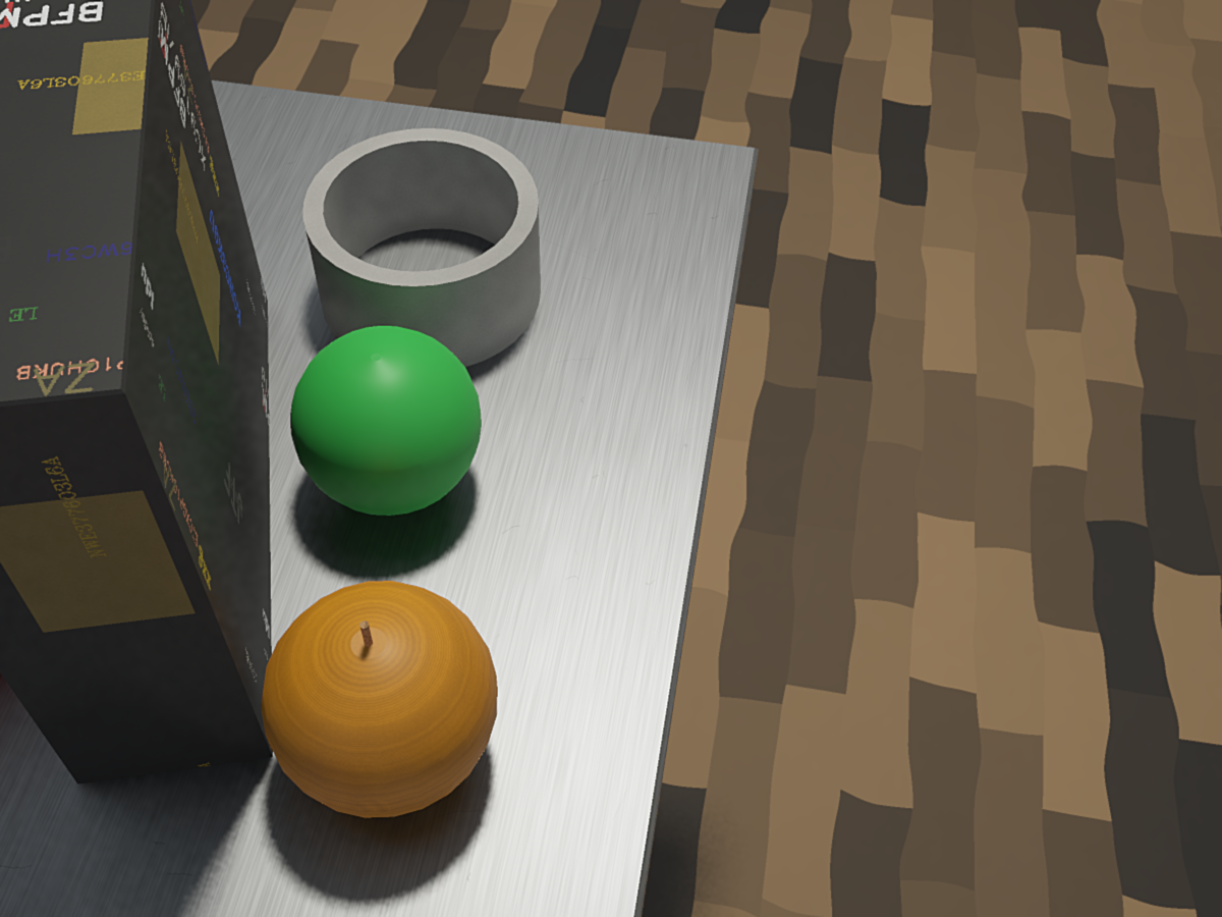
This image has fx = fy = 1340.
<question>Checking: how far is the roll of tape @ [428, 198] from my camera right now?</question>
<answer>Approx. 57 centimeters</answer>
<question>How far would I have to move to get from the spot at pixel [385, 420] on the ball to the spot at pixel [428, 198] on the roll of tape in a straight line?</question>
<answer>Approx. 16.2 centimeters</answer>
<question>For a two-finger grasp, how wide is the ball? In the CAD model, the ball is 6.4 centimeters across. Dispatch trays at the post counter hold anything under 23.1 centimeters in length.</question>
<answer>6.4 centimeters</answer>
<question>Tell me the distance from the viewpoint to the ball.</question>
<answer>Approx. 43.8 centimeters</answer>
